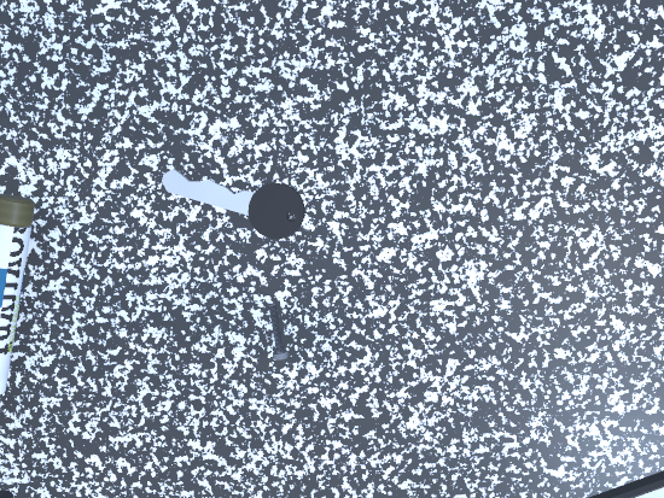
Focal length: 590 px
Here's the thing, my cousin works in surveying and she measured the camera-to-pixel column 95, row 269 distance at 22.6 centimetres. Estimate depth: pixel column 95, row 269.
That's 22.6 centimetres.
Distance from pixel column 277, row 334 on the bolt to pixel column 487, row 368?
It comes to 8.1 centimetres.
